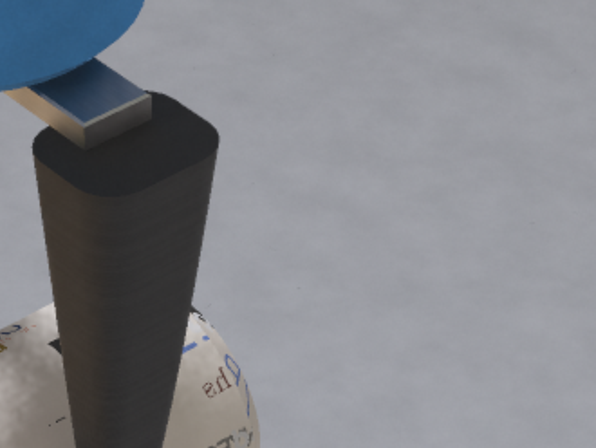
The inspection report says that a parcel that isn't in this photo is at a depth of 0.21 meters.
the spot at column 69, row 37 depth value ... 0.45 meters
